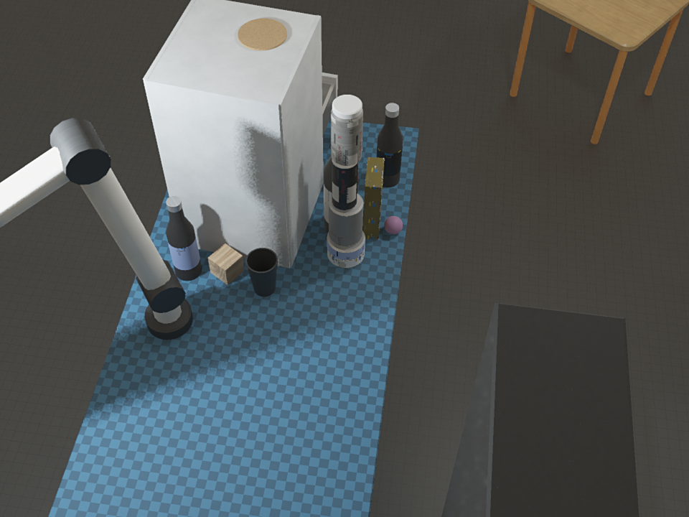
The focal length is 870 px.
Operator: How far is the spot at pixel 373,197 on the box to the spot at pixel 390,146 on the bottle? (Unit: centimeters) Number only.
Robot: 17
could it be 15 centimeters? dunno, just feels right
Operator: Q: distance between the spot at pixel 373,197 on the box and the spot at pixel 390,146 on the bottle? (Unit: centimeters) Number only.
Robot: 17
